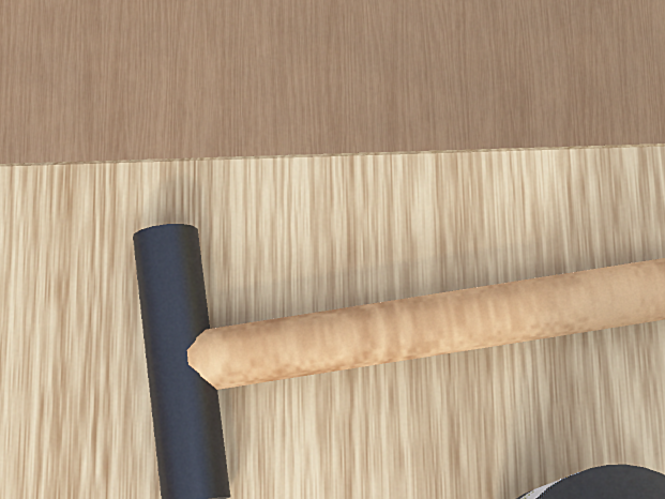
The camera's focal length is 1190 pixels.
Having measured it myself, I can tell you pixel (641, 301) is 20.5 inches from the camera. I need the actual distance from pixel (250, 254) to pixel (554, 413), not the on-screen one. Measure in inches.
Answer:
6.3 inches.
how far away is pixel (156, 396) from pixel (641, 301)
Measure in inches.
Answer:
8.6 inches.
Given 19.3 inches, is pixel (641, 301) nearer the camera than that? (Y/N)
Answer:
N.
